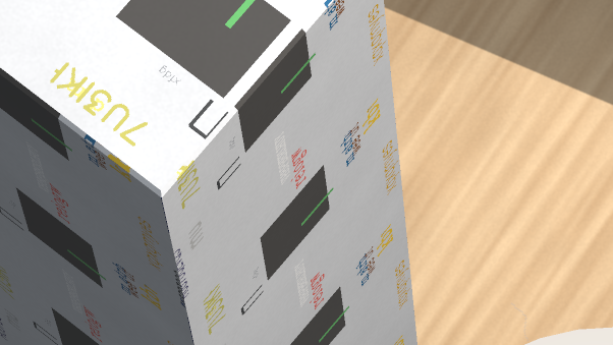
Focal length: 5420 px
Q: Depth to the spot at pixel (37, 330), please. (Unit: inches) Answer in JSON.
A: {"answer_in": 43.8}
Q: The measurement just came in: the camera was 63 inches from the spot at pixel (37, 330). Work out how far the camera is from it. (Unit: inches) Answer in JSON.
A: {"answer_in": 63}
